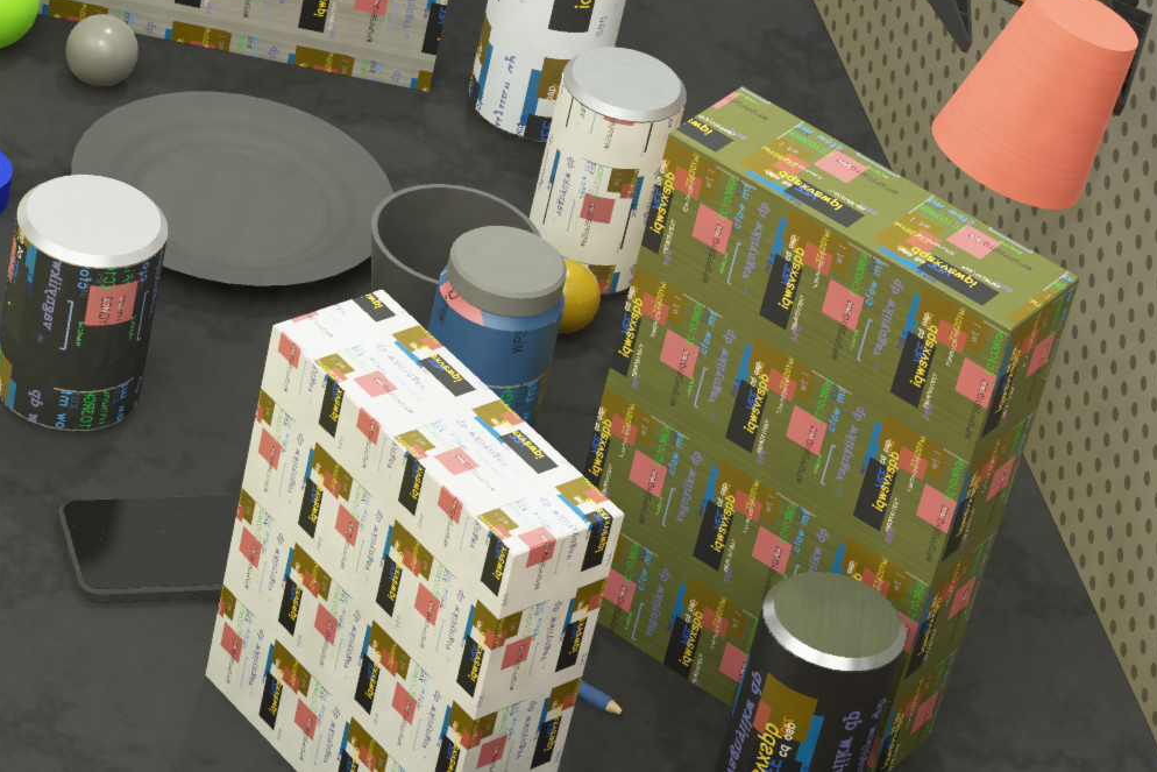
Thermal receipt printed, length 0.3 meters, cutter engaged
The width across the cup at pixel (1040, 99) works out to 0.07 meters.
